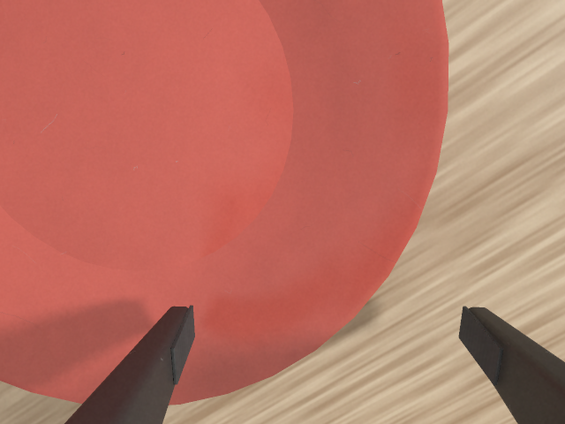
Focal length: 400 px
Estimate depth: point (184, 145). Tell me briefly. Depth: 139 mm.
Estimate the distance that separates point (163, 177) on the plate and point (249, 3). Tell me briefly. Just about 65 mm.
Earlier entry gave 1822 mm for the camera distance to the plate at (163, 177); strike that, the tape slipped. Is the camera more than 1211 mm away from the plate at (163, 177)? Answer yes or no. No
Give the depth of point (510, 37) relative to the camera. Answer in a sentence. The depth is 131 mm.
